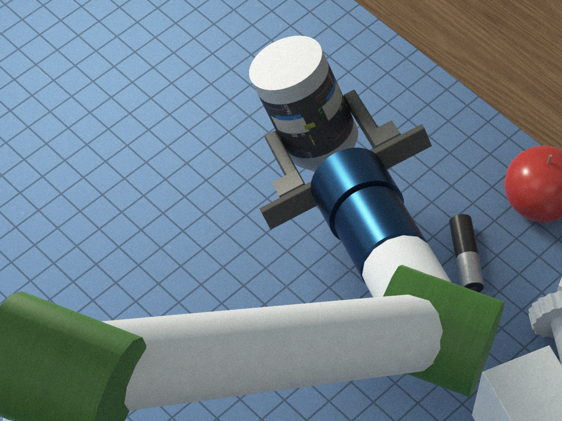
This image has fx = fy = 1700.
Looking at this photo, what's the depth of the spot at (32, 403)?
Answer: It's about 34.8 inches away.
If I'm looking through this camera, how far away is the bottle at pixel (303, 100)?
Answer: It's about 49.4 inches away.
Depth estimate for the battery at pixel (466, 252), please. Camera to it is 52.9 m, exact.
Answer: It looks closer to 52.9 inches, so I'd double-check that 52.9 m.
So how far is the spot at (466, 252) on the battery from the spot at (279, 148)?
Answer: About 7 inches, straight-line.
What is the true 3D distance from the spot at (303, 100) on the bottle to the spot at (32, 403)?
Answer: 17.2 inches or so.
